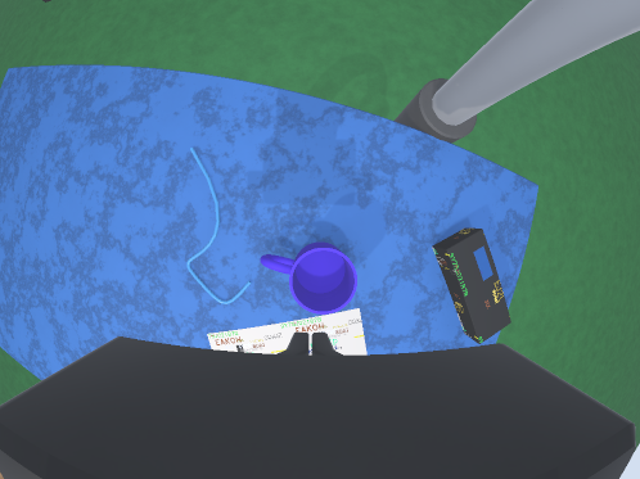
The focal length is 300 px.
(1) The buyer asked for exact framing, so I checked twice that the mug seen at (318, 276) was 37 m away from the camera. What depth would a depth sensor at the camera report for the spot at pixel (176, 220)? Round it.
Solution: 37 centimetres
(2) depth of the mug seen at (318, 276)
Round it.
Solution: Roughly 37 centimetres. The 37 m figure must have the wrong number or unit.
